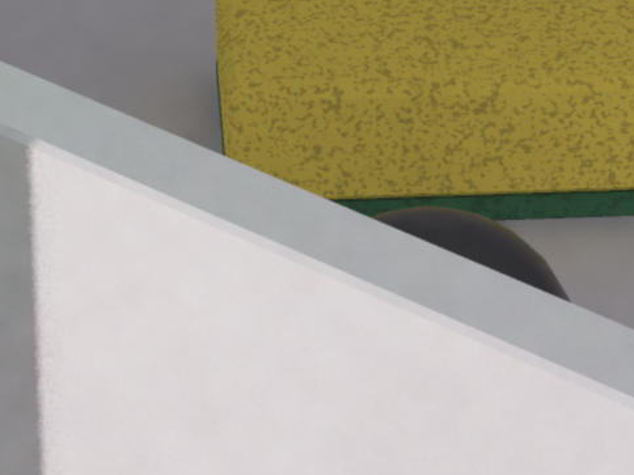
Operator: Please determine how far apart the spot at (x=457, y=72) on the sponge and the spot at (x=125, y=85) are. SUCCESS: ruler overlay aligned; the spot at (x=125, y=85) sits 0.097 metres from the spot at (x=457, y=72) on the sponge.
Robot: 0.097 metres
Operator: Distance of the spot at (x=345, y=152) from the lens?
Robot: 0.925 metres
